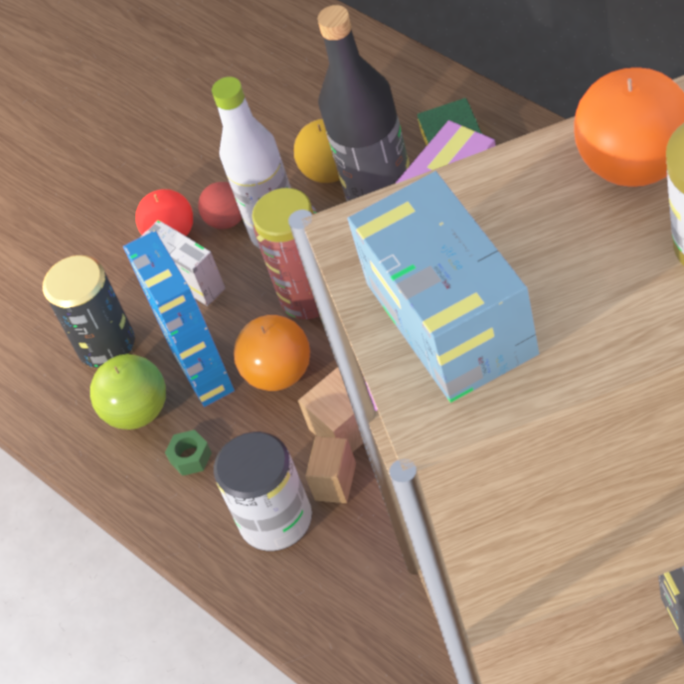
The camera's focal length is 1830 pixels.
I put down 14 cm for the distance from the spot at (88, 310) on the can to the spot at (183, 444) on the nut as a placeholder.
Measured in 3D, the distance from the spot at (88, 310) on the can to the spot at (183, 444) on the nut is 17 cm.
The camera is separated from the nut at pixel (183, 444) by 188 cm.
